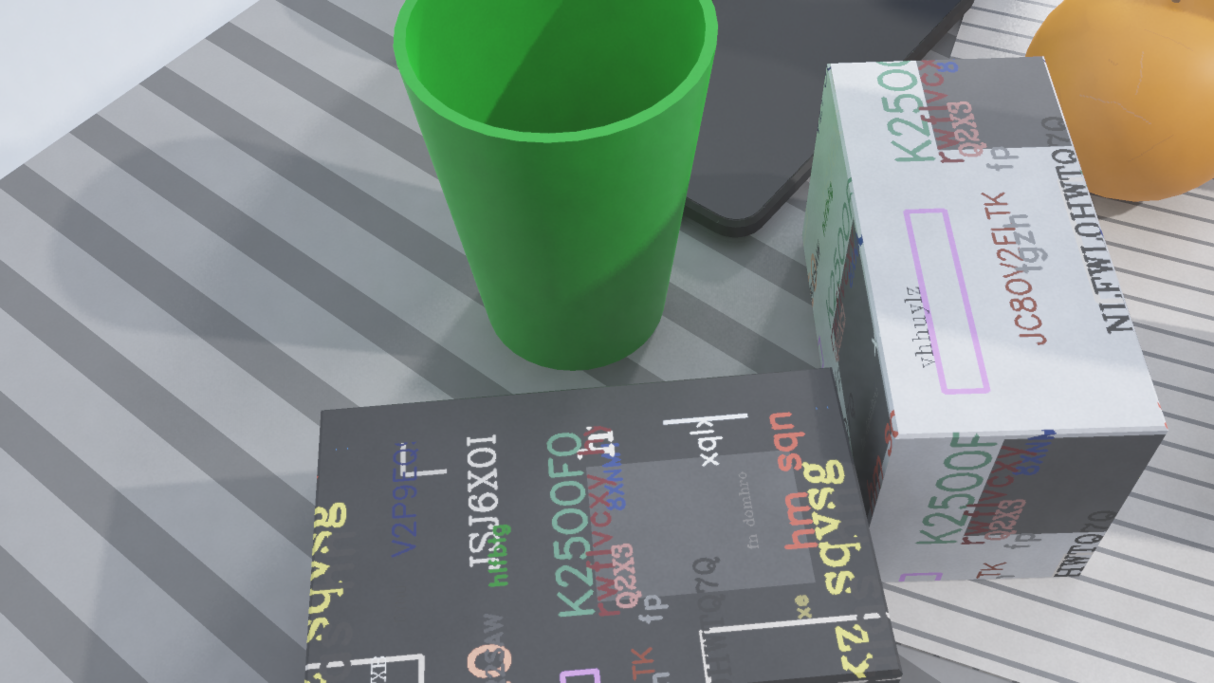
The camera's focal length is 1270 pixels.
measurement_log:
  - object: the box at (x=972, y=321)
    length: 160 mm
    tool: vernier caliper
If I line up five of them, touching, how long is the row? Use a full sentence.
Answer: That would be 800 mm.
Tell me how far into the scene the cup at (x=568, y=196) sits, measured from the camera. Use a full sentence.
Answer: Relative to the camera, the cup at (x=568, y=196) sits at a depth of 343 mm.
